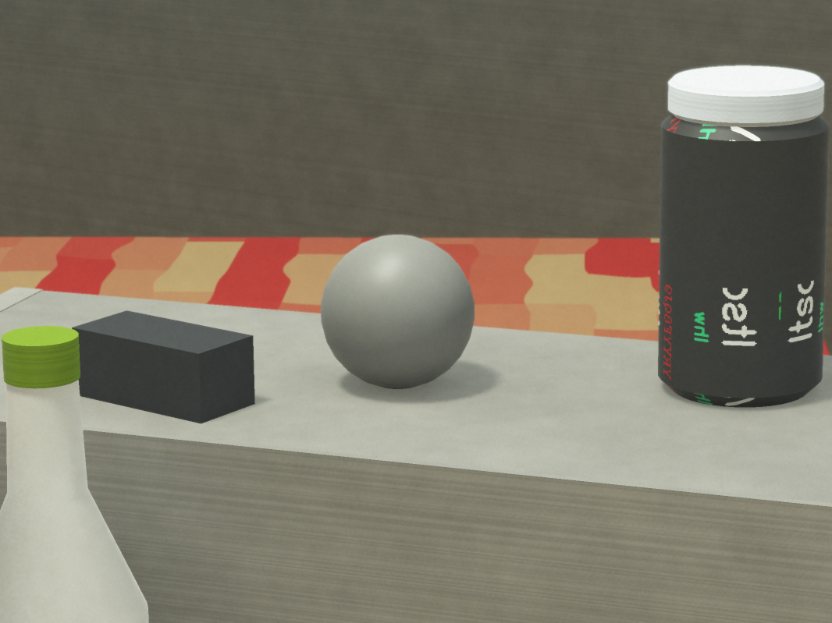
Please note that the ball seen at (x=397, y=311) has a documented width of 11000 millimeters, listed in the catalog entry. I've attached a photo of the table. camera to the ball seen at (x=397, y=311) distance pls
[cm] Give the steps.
11000 millimeters can't be right, so I'll go by the picture.
True size ~ 6.5 cm
Edge pixels: (321, 311), (474, 311)
Size in the image = 474 - 321 = 153 px
Focal length ~ 2660 px
Distance from the camera = focal length * true size / size in the image = 2660 * 6.5 / 153 = 113.0 cm
